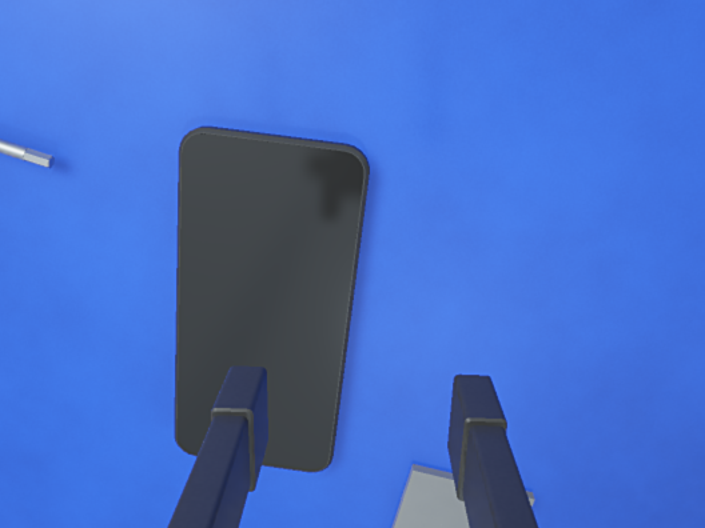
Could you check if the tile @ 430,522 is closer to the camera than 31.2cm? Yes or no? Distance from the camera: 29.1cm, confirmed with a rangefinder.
Yes.
